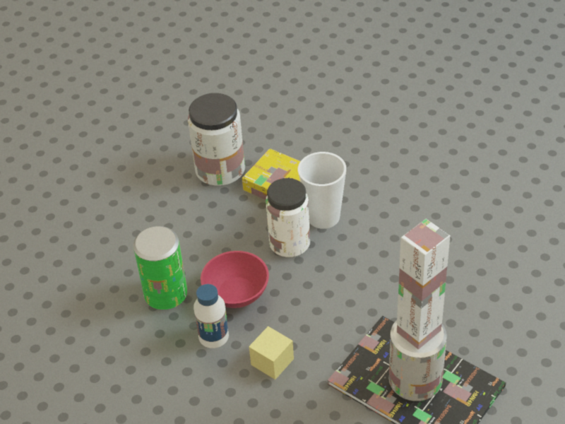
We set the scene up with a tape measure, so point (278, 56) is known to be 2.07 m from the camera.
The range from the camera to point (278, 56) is 2.07 m.
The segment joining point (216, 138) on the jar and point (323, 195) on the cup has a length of 0.2 m.
